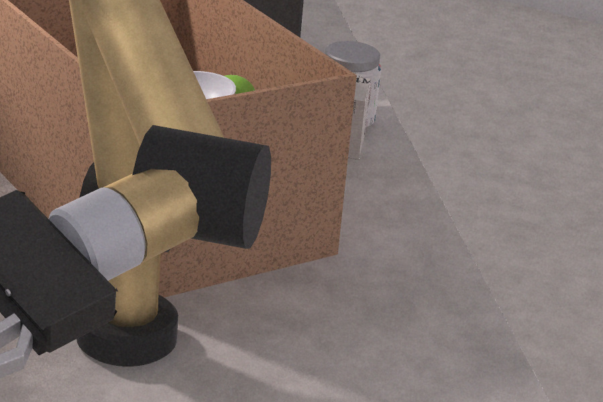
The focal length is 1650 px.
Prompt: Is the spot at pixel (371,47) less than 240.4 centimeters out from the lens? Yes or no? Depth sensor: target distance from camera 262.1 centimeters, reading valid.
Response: No

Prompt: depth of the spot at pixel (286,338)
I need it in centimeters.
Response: 205.8

